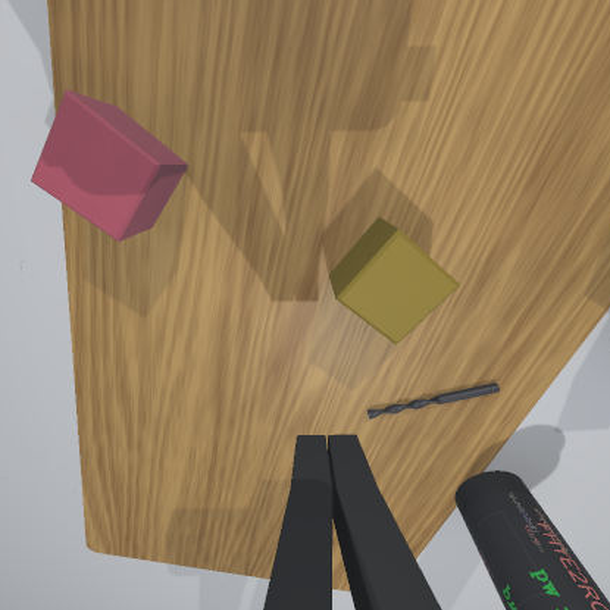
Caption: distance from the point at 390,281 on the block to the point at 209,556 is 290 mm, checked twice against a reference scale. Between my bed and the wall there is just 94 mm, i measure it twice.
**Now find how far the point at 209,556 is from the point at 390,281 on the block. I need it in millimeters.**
It's 290 mm.

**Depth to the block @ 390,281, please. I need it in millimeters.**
That's 130 mm.

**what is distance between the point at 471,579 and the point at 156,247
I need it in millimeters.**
I get 381 mm.

